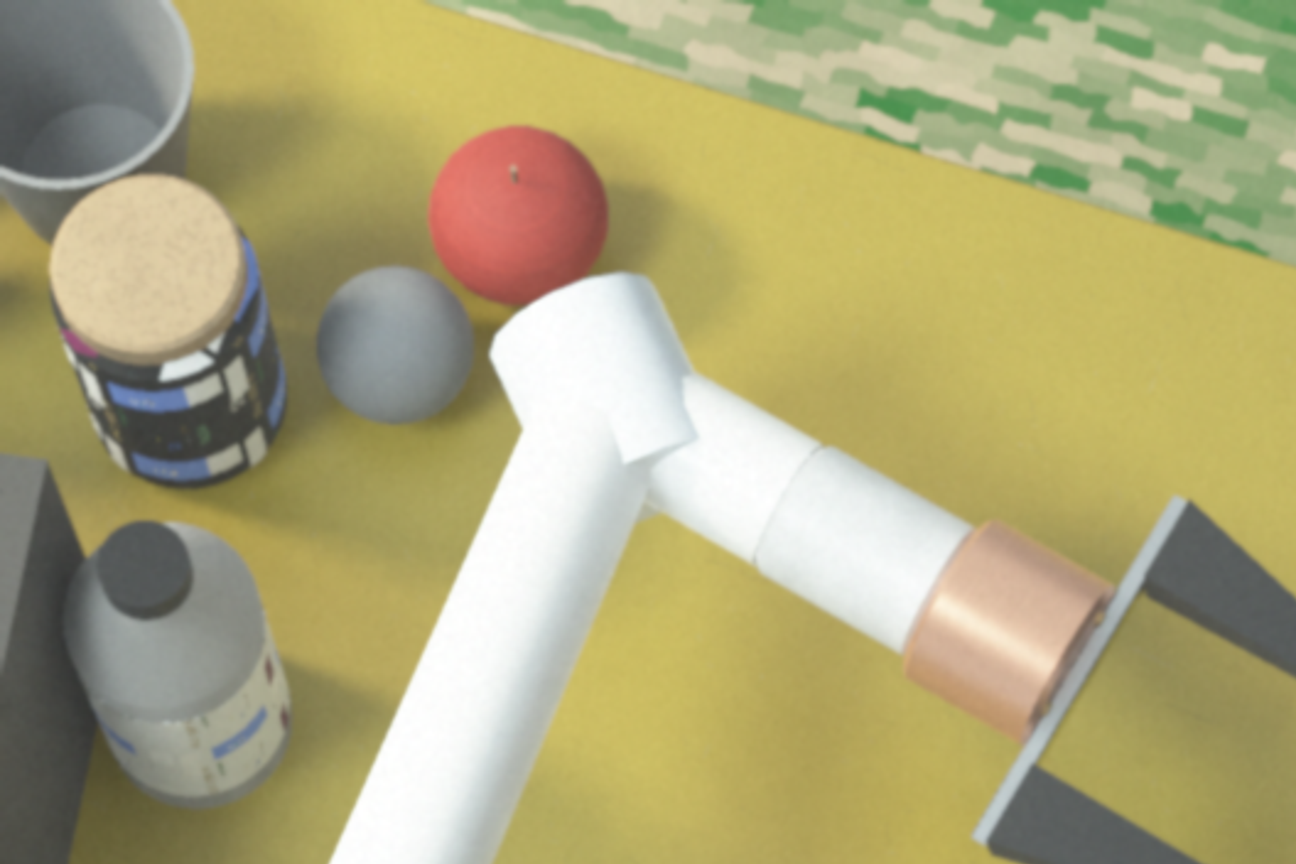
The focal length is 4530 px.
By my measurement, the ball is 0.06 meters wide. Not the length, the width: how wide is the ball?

0.06 meters

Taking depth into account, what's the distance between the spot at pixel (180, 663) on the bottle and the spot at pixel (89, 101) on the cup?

0.32 meters

